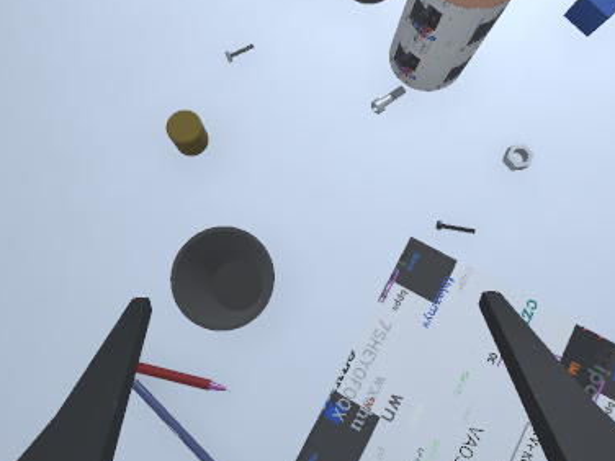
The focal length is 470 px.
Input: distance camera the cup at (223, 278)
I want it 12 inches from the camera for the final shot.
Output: about 15.1 inches
